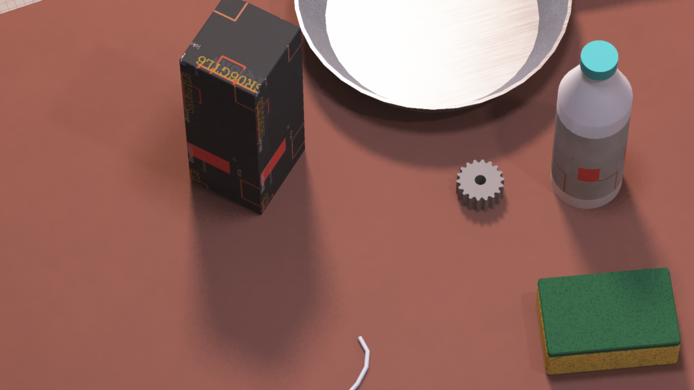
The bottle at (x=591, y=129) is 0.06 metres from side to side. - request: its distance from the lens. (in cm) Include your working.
Real span = 6.0 cm, as given
Edge pixels: (555, 120), (628, 128)
Span in pixels = √((628 − 555)² + (128 − 120)²) = 73 px
Focal length ≈ 3390 px
Distance = focal length × real span / span in pixels = 3390 × 6.0 / 73 = 278.6 cm
